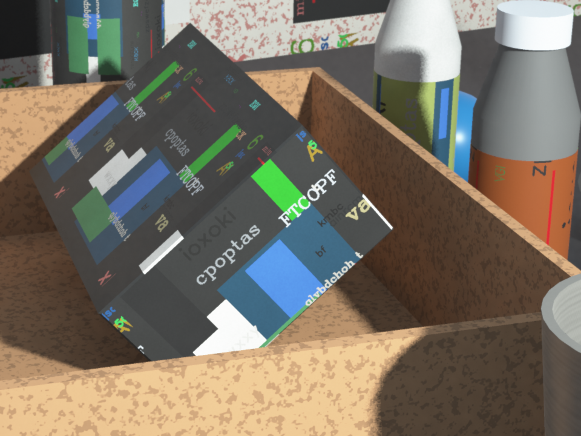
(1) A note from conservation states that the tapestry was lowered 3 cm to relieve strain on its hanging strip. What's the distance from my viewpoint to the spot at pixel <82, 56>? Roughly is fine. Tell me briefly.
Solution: About 75 cm.
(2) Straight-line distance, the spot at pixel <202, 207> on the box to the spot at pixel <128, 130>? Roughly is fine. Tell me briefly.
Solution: It comes to 11 cm.
